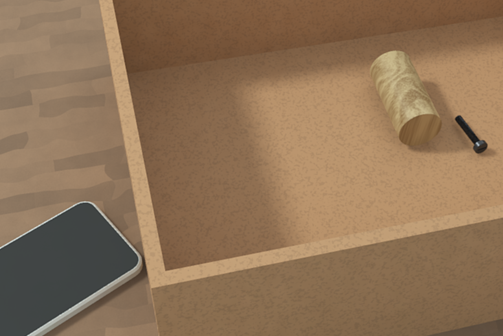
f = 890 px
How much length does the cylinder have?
Along its longest axis, the cylinder measures 8.1 cm.
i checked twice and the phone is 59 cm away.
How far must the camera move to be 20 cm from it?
It works out to 39 cm.
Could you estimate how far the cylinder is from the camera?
The cylinder has a depth from the camera of 68.6 cm.
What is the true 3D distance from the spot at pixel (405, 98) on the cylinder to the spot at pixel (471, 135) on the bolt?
The 3D distance between the spot at pixel (405, 98) on the cylinder and the spot at pixel (471, 135) on the bolt comes to 6.2 cm.
